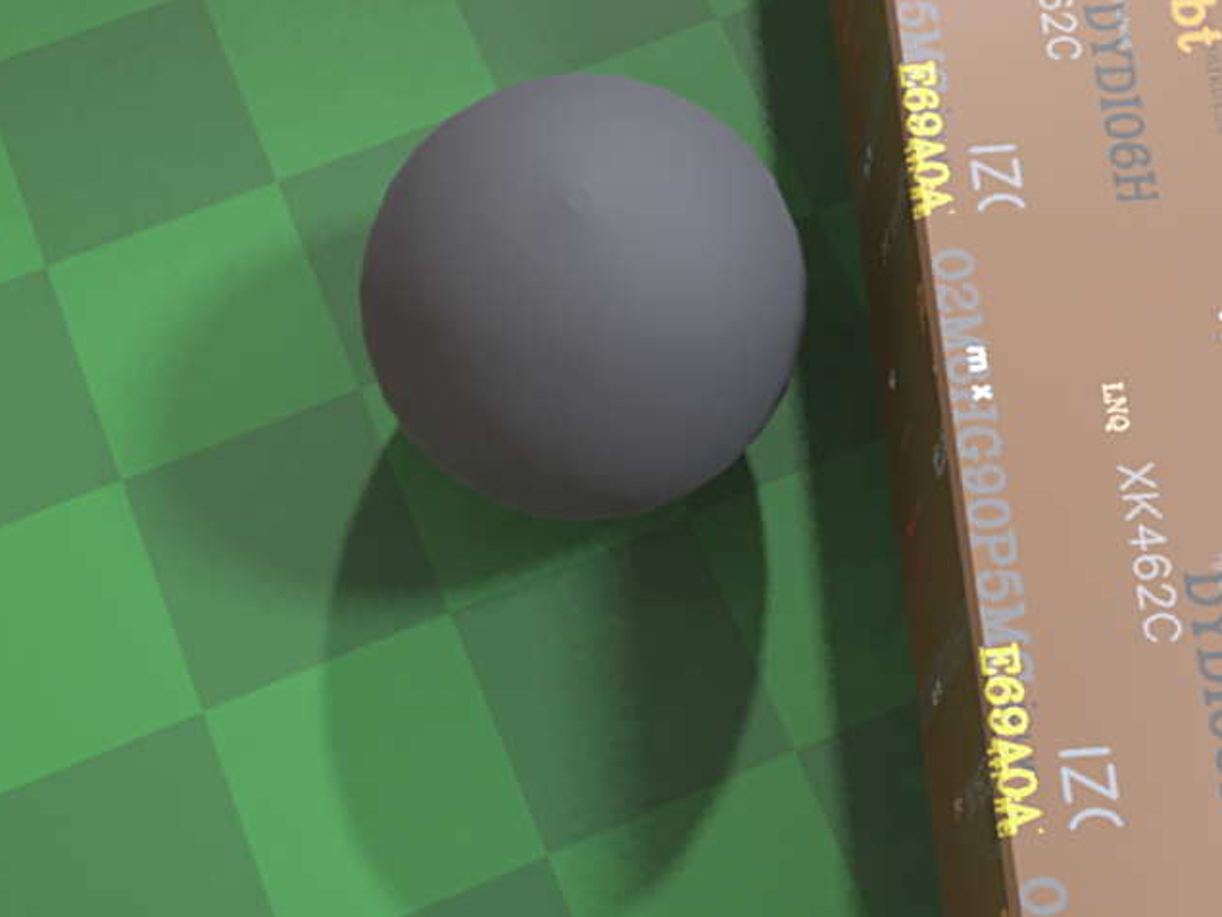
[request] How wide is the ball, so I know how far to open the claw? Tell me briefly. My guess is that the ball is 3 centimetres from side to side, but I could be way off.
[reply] I'd estimate 4.1 centimetres.
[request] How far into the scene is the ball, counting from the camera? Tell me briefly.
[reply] About 20.1 centimetres from the camera.
